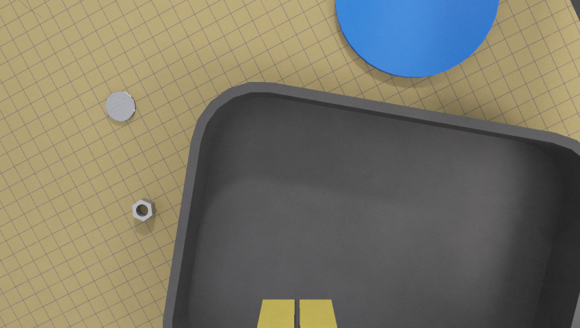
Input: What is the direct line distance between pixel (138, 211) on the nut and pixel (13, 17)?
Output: About 15.3 cm.
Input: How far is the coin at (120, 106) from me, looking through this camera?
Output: About 25.1 cm.
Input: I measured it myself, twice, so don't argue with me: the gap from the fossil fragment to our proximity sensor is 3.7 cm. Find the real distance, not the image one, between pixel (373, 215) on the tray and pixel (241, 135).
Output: About 10.1 cm.
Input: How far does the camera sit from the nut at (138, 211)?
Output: About 25.5 cm.
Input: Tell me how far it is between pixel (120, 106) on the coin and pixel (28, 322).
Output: About 16.8 cm.
